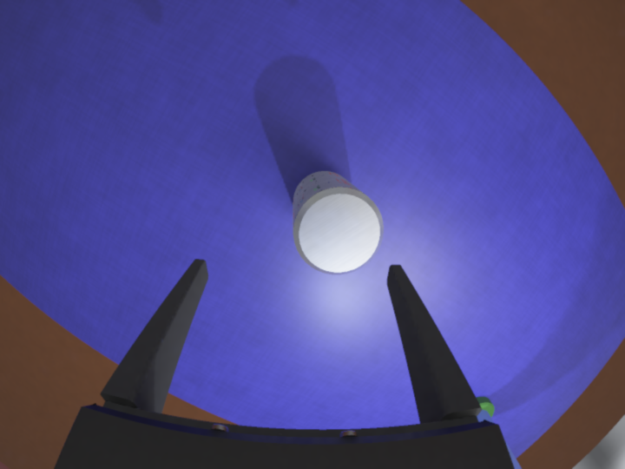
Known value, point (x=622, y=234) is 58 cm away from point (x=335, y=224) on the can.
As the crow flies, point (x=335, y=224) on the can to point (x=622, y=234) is 58 cm.
